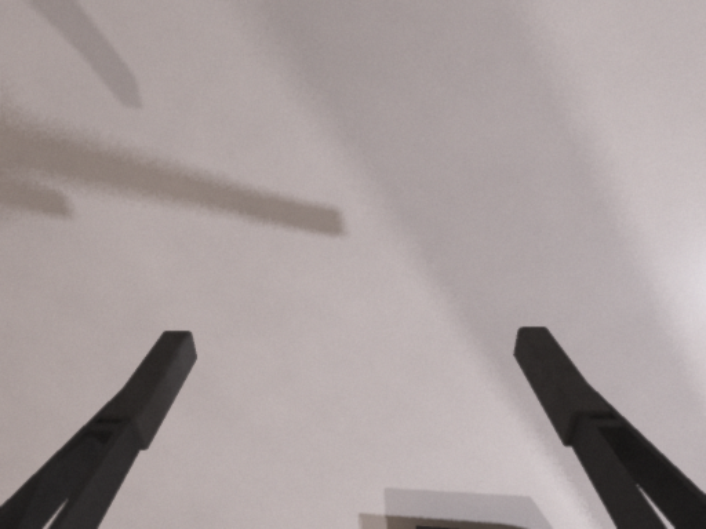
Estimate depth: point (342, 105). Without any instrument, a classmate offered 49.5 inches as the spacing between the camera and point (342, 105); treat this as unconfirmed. Along the camera's viewing axis, point (342, 105) is 5.7 inches out.
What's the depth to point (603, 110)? The distance between the lens and point (603, 110) is 5.2 inches.
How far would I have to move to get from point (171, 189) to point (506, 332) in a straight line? The distance from point (171, 189) to point (506, 332) is 5.6 inches.
